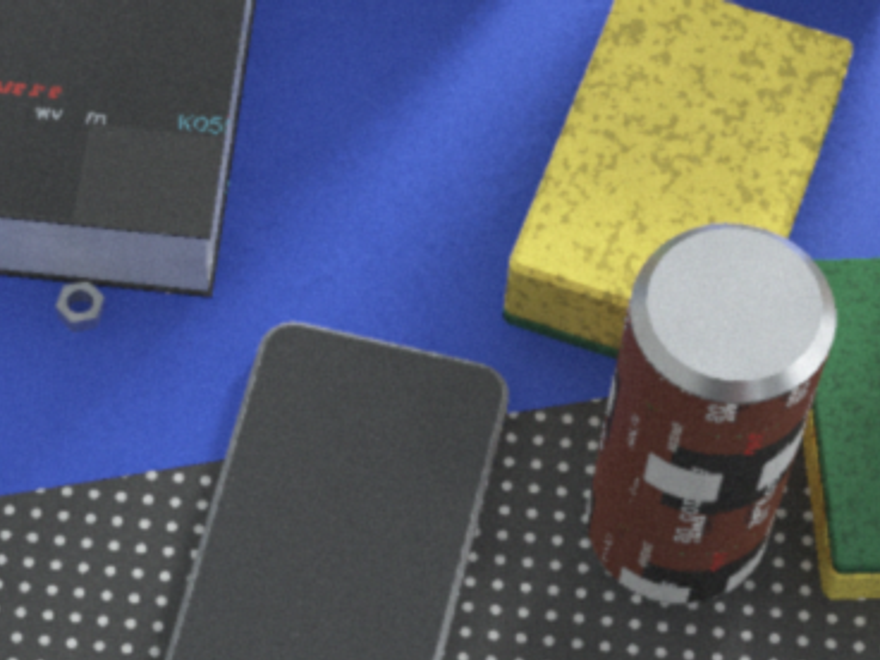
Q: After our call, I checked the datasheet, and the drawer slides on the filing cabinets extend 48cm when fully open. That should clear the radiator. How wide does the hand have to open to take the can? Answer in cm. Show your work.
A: Depth ~ 86.1 cm
Opposite edges: (611, 390), (799, 437)
Apparent span = sqrt((799 - 611)**2 + (437 - 390)**2) = 194 px
Focal length ~ 3240 px
Real span = depth * apparent span / focal length = 86.1 * 194 / 3240 = 5.2 cm
